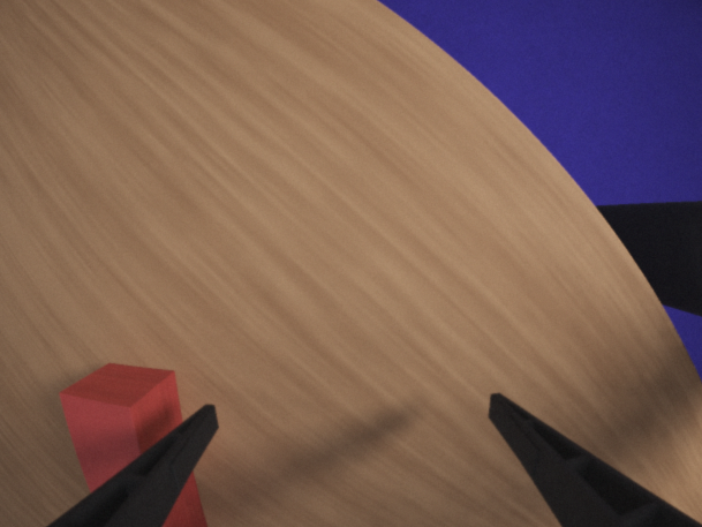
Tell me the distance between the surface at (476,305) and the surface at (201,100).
14 cm
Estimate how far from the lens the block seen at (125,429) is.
The block seen at (125,429) sits about 11 cm away.
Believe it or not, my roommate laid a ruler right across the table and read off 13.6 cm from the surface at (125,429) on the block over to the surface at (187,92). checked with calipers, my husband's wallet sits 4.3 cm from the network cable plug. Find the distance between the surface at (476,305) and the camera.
The depth is 14.3 cm.
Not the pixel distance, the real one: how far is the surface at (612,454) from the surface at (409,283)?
15.6 cm
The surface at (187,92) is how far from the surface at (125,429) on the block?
I get 13.6 cm.
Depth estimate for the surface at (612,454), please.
15.1 cm.
